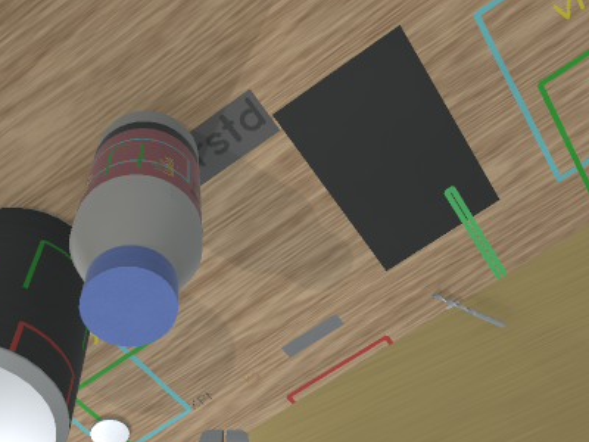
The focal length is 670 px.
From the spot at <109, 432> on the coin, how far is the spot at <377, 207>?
8 inches
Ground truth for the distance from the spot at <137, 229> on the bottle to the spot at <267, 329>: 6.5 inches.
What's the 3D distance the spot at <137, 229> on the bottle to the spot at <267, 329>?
From what you told me, 6.5 inches.
